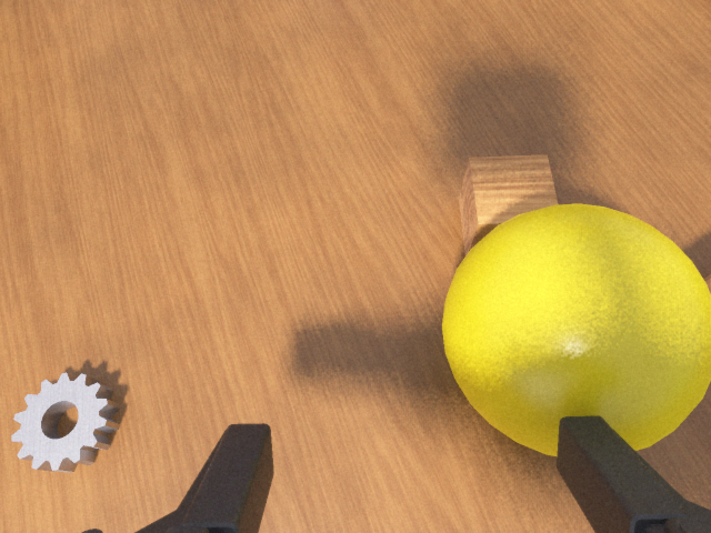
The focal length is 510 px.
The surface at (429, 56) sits 246 millimetres from the camera.
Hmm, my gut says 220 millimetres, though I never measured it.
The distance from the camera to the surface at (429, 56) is 246 millimetres.
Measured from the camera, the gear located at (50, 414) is 173 millimetres away.
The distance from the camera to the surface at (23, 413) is 170 millimetres.
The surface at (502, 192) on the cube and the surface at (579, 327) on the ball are 75 millimetres apart.
